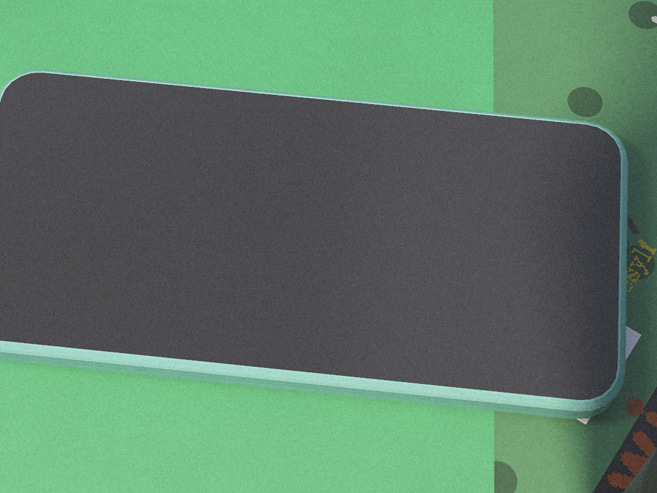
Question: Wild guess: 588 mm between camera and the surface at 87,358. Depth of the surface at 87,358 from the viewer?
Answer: 288 mm

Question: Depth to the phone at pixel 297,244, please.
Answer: 299 mm

